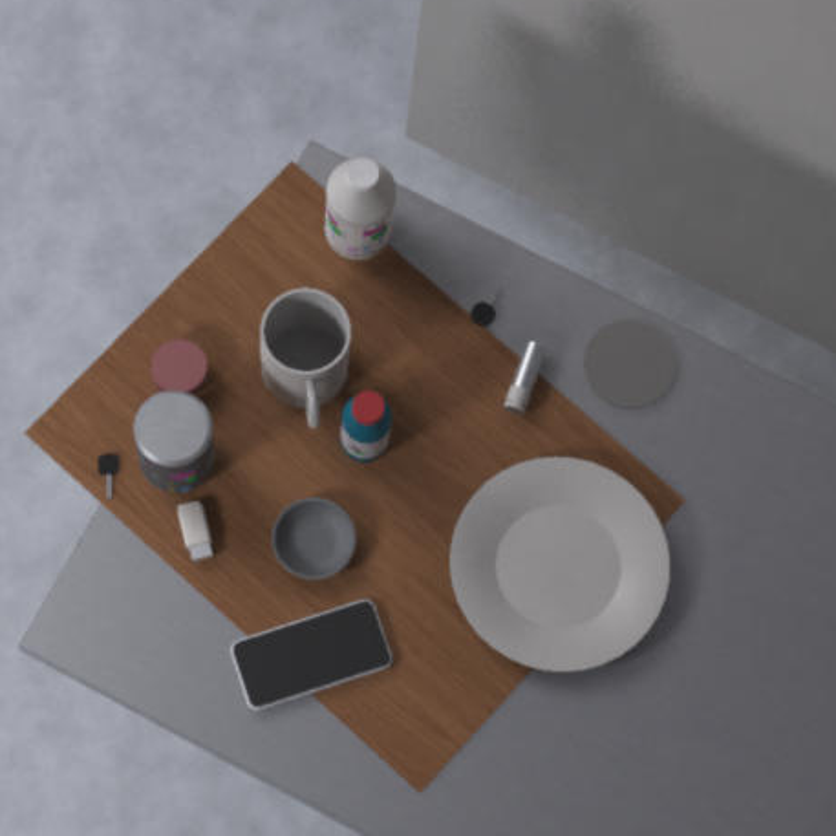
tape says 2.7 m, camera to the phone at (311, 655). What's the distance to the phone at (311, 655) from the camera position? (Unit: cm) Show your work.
Depth ≈ 270.0 cm (from the question)
No estimate is needed, so the answer is 270.0 cm.
